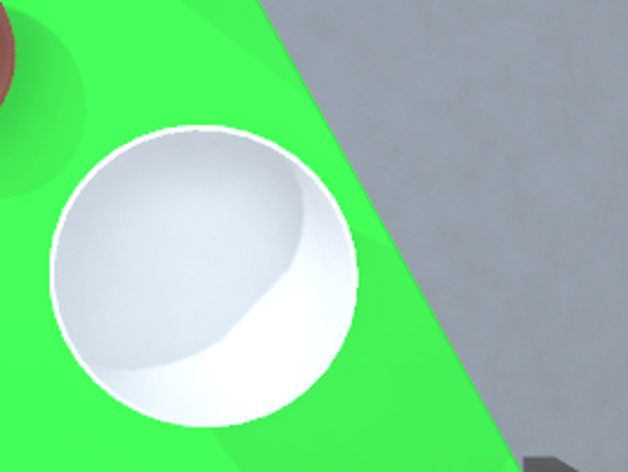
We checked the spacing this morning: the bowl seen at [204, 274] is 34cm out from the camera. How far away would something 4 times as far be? That would be 136cm.
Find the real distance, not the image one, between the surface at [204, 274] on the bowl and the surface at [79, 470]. I get 11.4cm.
